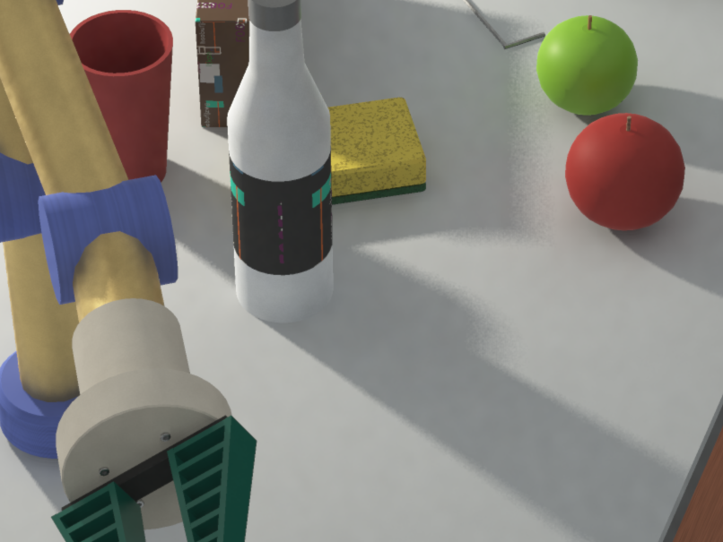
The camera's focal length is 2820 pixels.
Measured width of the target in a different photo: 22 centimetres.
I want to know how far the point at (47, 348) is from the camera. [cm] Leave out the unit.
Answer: 159
